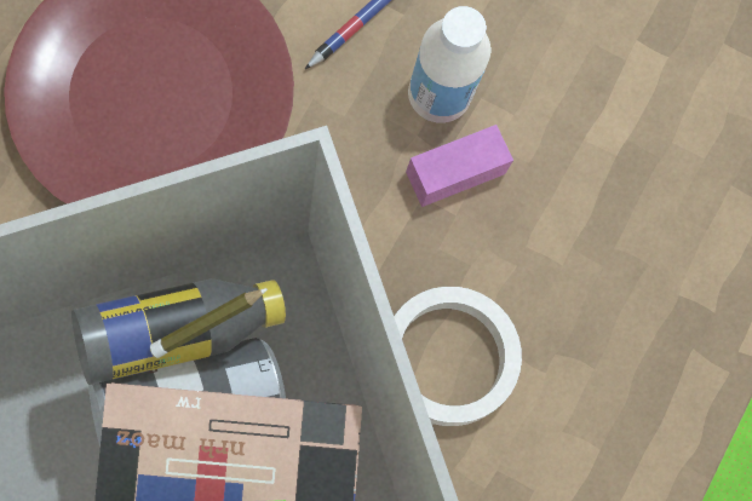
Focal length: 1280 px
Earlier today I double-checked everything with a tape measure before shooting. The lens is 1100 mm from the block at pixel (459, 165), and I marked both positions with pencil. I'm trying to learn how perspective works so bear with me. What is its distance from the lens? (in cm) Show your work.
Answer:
Depth = 110.0 cm (as stated)
There's nothing to calculate: the depth is 110.0 cm.
